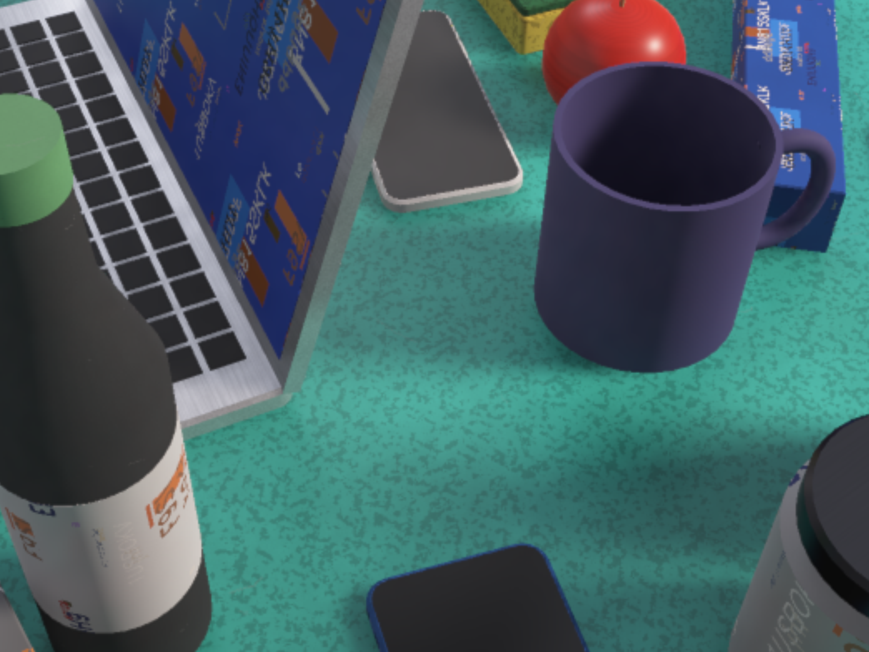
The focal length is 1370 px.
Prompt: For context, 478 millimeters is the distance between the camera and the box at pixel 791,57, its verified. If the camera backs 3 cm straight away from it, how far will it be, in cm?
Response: 50.8 cm

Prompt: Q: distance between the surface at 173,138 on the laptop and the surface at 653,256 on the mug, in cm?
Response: 17.1 cm

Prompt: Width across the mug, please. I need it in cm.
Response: 6.8 cm

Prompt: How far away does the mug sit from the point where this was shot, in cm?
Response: 38.2 cm

